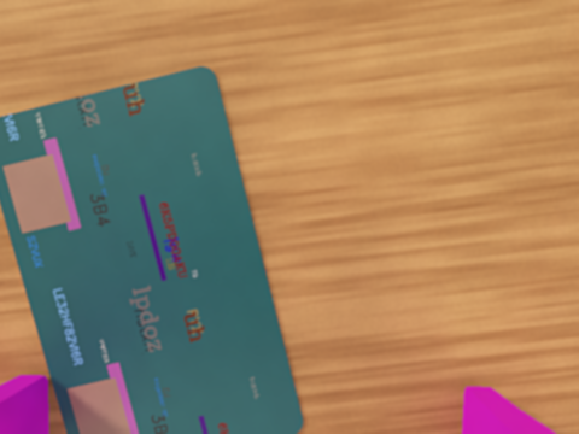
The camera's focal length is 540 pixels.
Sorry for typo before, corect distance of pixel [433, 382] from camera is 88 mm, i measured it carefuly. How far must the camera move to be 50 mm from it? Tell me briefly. Going by the figure you gave, it's 38 mm.
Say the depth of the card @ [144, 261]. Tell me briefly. It's 87 mm away.
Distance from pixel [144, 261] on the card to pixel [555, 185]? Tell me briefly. I get 67 mm.
